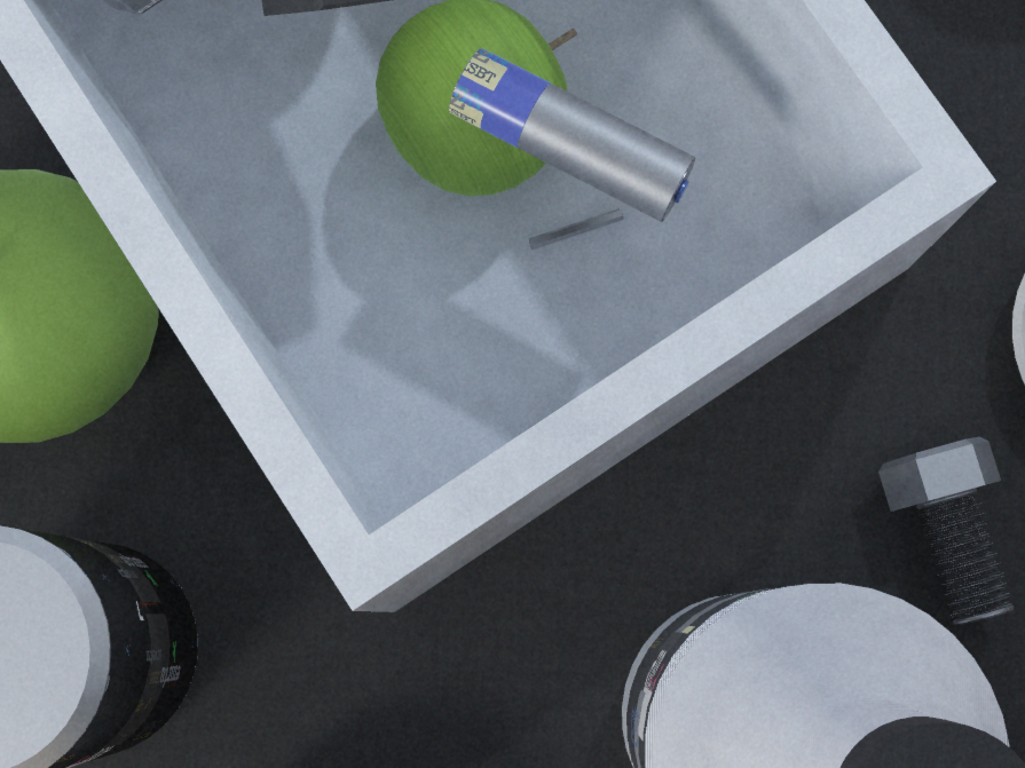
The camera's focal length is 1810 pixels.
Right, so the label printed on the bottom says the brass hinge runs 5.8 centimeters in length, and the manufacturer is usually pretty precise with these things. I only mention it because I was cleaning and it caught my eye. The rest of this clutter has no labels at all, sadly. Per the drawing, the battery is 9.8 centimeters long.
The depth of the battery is 70.1 centimeters.
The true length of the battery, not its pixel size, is 9.8 centimeters.
